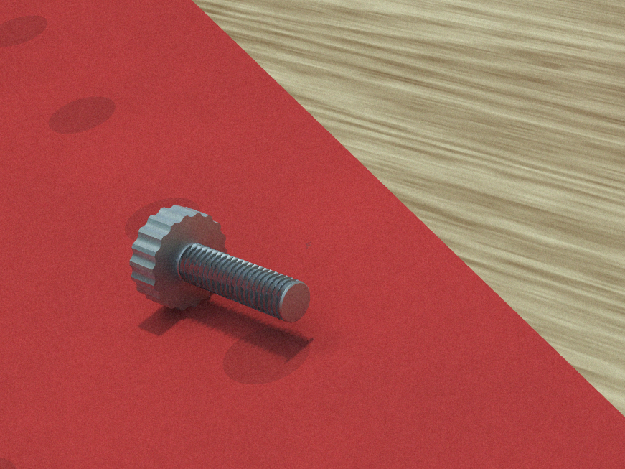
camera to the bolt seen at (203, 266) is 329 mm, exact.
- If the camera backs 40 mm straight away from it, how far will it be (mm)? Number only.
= 369
